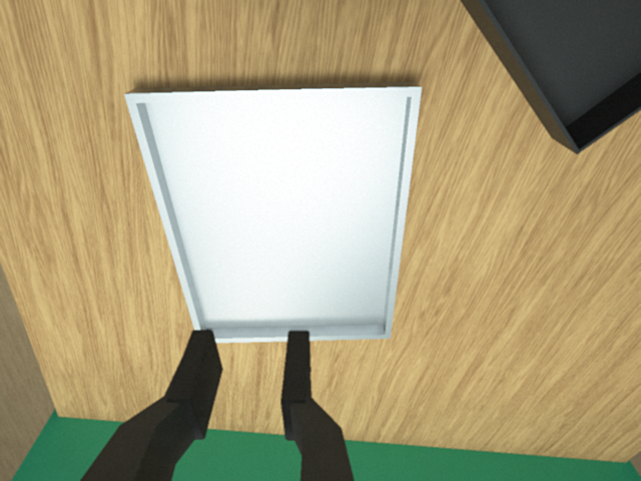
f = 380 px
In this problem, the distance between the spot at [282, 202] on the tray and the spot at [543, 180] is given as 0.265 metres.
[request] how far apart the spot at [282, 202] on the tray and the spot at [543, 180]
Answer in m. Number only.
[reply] 0.265
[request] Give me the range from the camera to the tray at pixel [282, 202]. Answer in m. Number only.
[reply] 0.387
